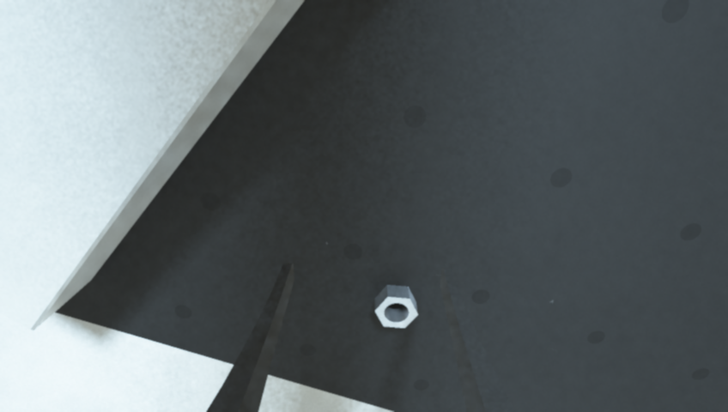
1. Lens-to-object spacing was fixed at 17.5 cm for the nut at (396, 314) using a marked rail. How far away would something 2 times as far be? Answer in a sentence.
It works out to 35 cm.
